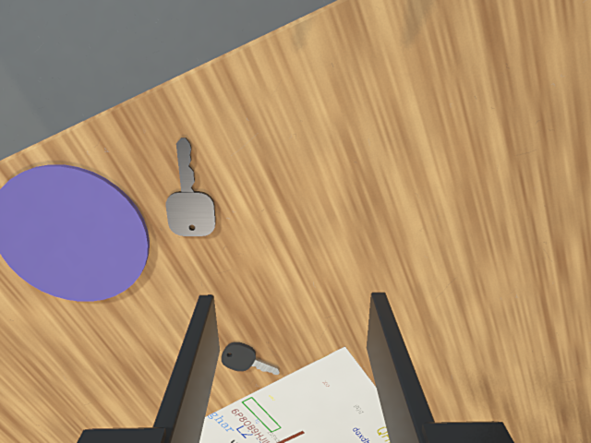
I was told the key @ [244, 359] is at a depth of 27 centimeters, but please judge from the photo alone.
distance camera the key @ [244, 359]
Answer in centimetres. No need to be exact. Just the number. 28
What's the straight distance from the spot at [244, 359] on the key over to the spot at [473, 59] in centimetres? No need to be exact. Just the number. 23
